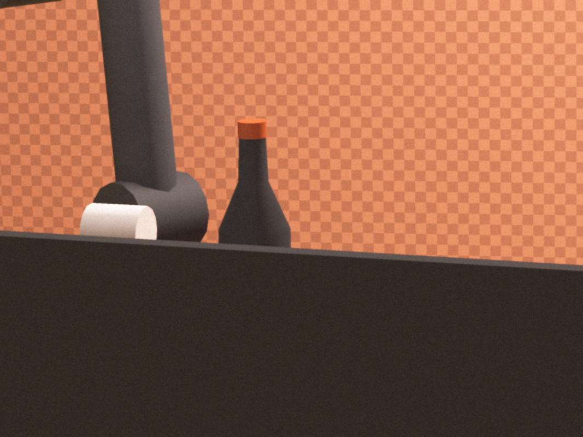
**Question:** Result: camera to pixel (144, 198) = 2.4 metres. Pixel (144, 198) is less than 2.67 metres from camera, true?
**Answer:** Yep.

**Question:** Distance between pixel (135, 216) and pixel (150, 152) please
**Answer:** I get 0.26 metres.

